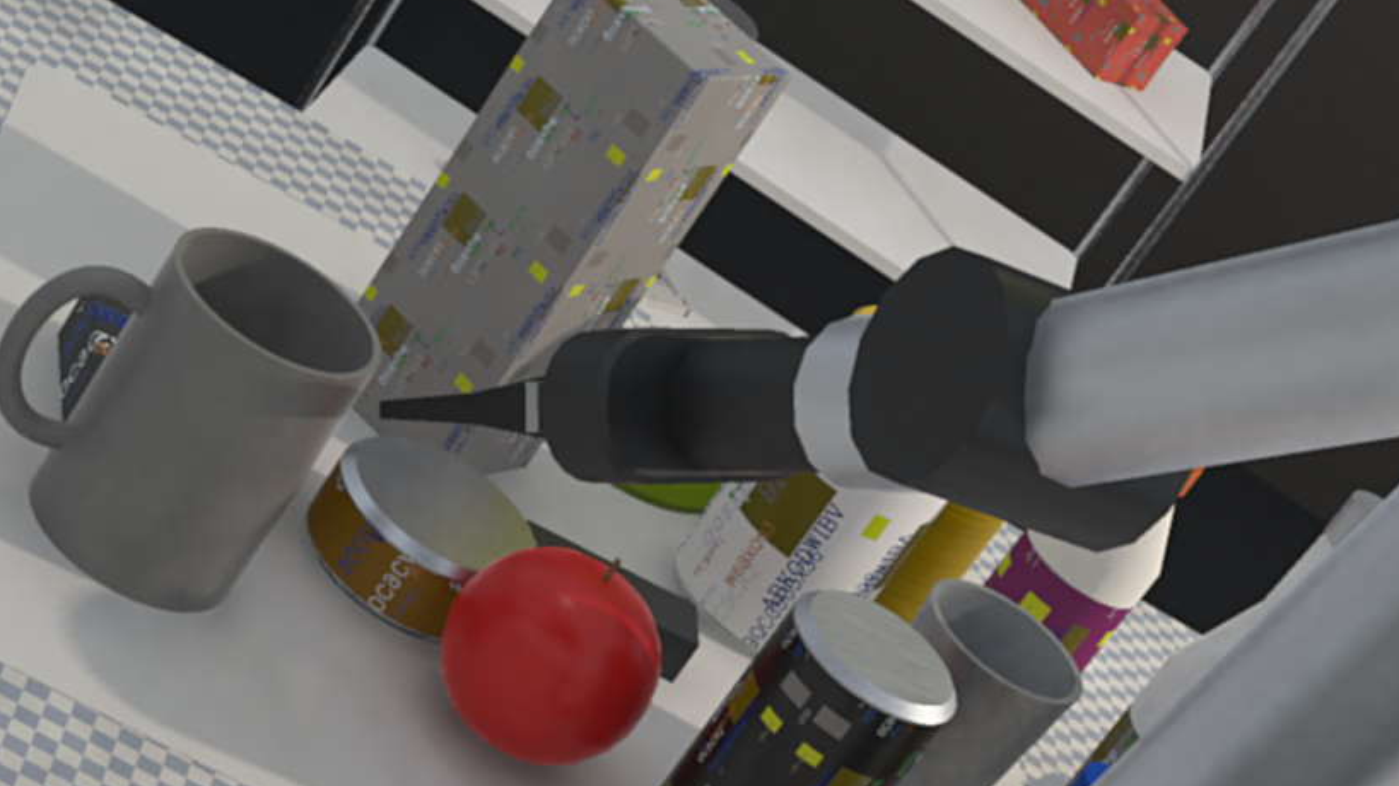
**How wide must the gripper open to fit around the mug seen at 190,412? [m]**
0.11 m

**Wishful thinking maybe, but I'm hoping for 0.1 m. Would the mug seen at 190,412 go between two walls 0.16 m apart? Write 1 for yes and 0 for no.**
1

